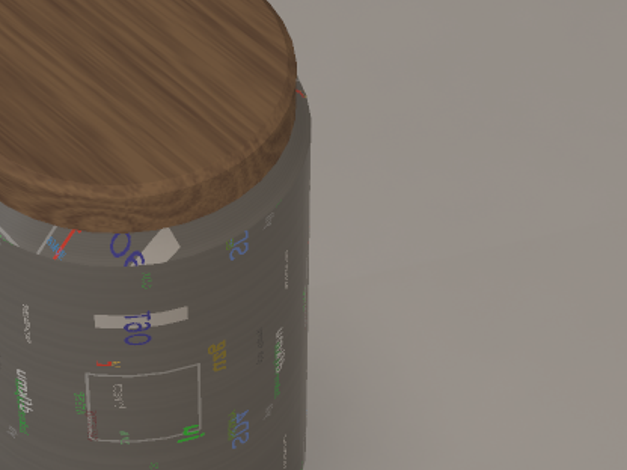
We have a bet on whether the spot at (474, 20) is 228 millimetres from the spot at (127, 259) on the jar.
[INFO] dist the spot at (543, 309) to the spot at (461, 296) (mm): 22
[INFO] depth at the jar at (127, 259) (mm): 718
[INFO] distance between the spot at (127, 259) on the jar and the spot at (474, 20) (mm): 251
